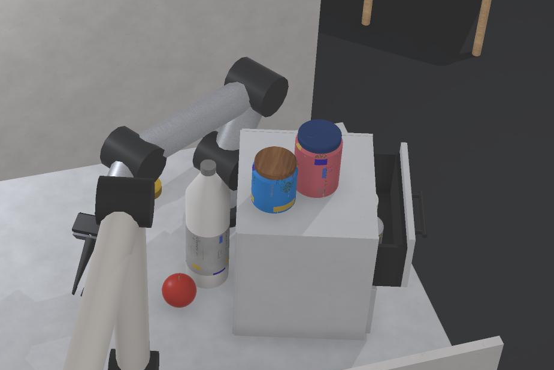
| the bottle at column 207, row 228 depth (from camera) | 250 cm. |
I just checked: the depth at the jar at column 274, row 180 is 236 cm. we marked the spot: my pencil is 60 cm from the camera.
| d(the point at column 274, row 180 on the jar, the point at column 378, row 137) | 163 cm. |
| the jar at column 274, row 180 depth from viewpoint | 236 cm. |
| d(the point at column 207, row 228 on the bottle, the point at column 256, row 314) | 20 cm. |
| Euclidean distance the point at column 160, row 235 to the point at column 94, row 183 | 22 cm. |
